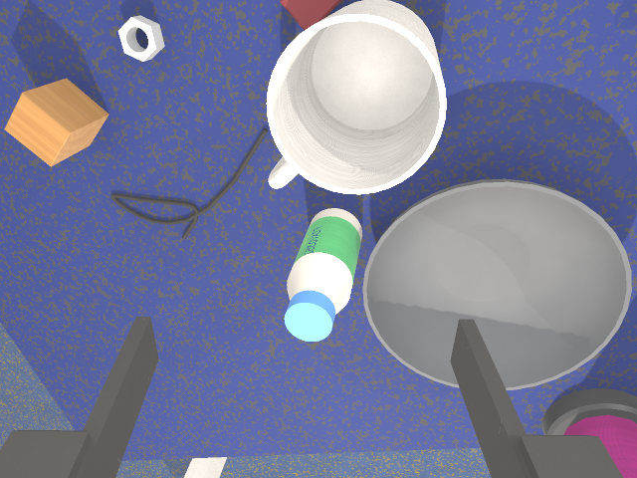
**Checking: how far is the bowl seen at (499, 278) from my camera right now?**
approximately 39 cm

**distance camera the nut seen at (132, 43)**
approximately 35 cm

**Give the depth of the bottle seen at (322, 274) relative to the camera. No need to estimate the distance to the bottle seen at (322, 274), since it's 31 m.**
About 31 cm, going by the photo. Is 31 m a typo?

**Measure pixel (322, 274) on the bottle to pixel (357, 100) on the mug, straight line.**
approximately 13 cm

